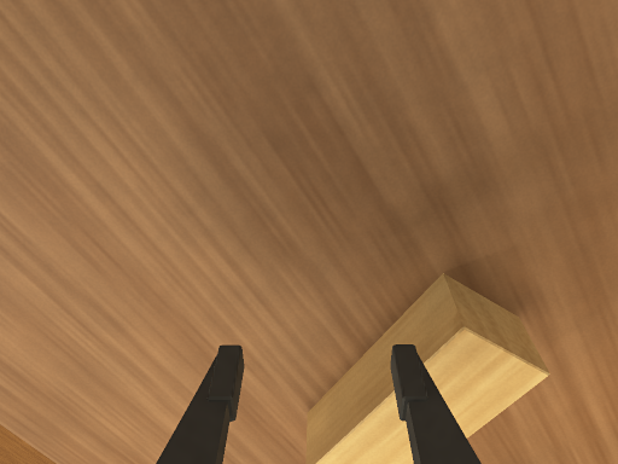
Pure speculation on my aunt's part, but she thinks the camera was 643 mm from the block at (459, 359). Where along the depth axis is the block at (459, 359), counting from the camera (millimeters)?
131 mm.
